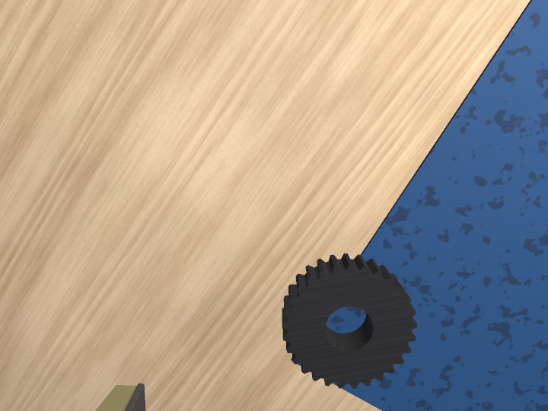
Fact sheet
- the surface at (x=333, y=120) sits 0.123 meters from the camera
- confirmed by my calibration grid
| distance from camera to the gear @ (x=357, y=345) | 0.126 meters. |
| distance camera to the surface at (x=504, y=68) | 0.118 meters. |
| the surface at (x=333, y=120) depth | 0.123 meters. |
